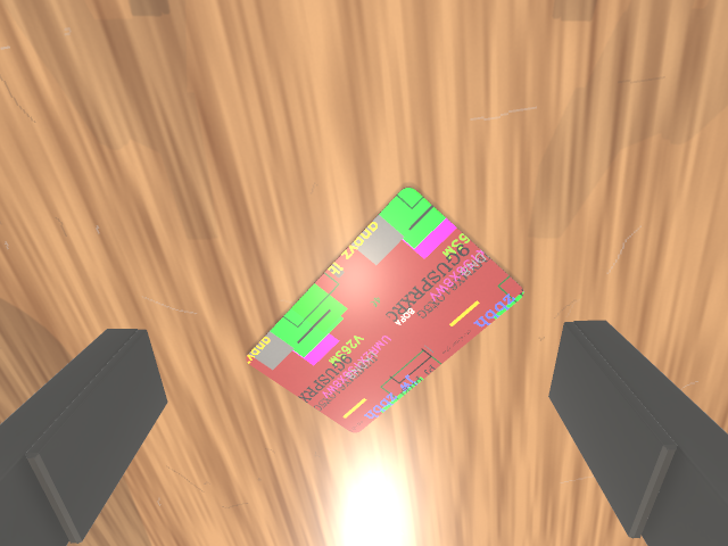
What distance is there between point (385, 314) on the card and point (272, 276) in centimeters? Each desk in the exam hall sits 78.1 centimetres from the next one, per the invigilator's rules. 4 centimetres.
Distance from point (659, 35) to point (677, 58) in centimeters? 0.8 centimetres.
